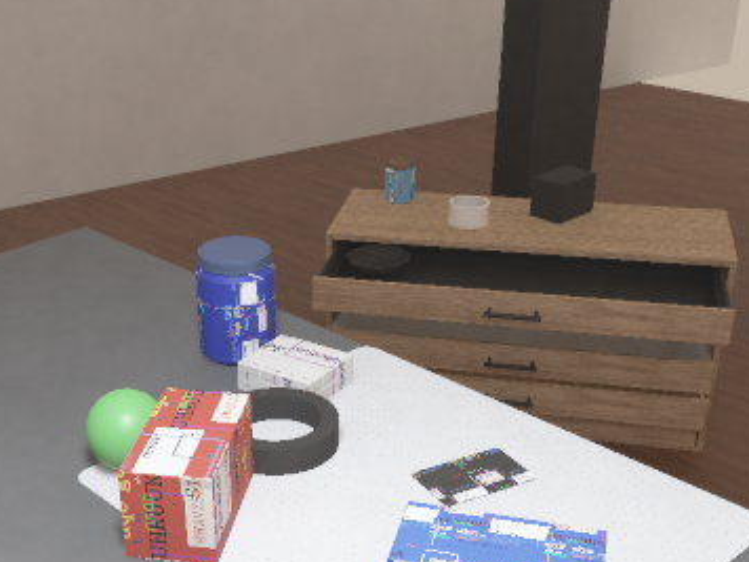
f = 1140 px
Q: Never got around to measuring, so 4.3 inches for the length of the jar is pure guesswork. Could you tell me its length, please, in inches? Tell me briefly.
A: Roughly 4.8 inches at its longest.
